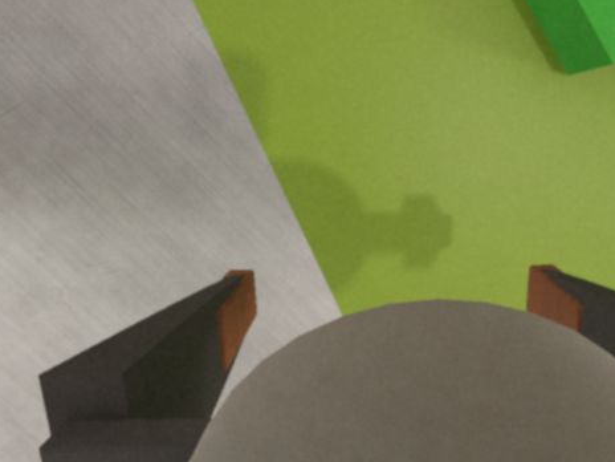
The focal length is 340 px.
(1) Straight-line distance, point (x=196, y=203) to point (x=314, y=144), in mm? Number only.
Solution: 78
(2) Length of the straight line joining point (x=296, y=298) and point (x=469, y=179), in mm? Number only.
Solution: 125
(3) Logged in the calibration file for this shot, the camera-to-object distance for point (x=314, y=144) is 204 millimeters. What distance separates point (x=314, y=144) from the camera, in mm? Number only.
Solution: 204
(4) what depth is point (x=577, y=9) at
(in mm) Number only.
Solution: 127
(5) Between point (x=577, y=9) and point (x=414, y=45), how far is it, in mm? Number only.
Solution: 80
